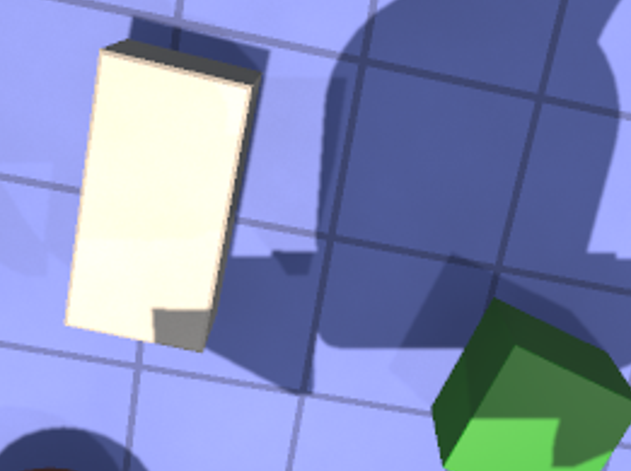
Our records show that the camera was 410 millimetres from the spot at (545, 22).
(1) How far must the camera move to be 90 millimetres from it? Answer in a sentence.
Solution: That comes to 320 millimetres.
